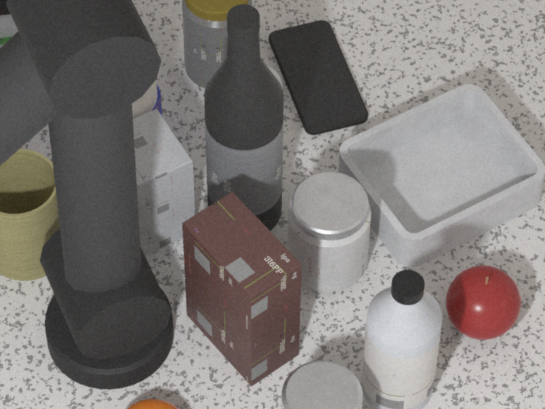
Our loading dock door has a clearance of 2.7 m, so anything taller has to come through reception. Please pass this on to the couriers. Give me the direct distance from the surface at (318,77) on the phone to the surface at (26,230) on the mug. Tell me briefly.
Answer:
That's roughly 0.39 m.
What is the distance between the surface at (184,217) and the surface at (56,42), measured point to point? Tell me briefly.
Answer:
The distance is about 0.49 m.
